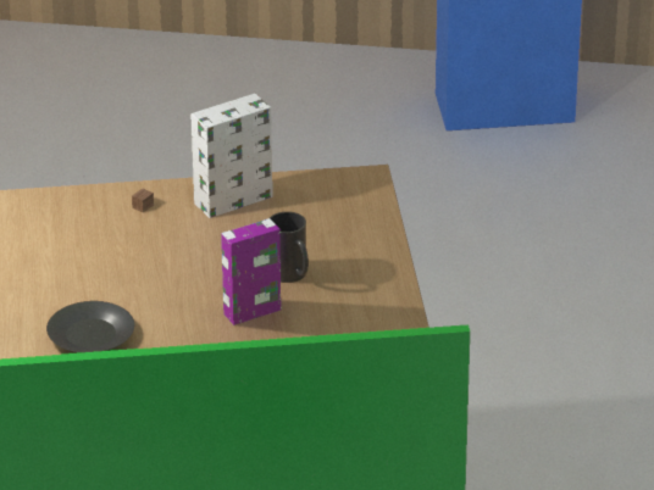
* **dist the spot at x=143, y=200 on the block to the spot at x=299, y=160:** 6.1 feet
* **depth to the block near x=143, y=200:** 18 feet
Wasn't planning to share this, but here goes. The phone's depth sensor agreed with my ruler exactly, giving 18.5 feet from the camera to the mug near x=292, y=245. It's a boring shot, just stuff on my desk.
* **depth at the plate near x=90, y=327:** 18.2 feet
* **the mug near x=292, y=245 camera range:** 18.5 feet
